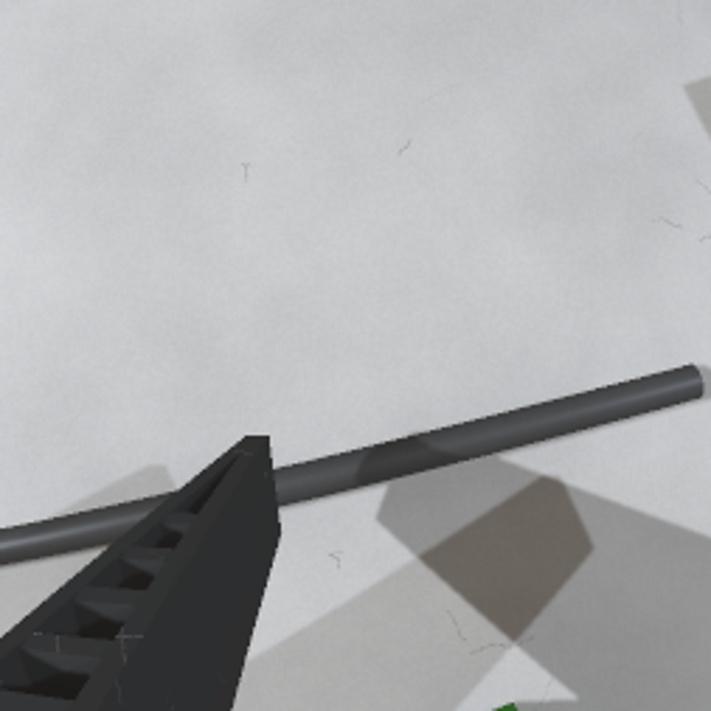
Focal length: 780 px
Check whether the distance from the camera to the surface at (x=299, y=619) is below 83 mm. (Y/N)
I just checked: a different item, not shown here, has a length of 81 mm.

N

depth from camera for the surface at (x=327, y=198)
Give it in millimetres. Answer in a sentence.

The surface at (x=327, y=198) has a depth from the camera of 138 mm.

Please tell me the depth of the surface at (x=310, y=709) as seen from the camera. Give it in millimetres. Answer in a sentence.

The depth of the surface at (x=310, y=709) is 129 mm.

